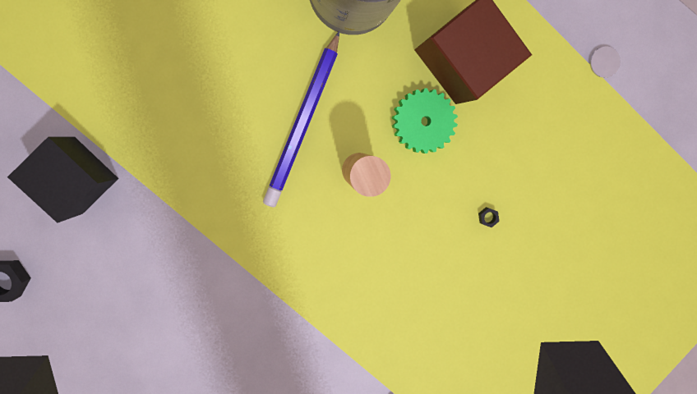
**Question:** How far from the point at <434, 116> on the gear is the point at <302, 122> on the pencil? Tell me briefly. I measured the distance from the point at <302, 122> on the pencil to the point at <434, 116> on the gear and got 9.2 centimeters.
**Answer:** It comes to 9.2 centimeters.

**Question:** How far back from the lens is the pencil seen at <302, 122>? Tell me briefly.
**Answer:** It's 38.4 centimeters away.

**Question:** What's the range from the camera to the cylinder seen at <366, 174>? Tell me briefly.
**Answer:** That's 33.7 centimeters.

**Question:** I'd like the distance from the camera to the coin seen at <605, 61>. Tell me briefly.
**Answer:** Depth: 40.5 centimeters.

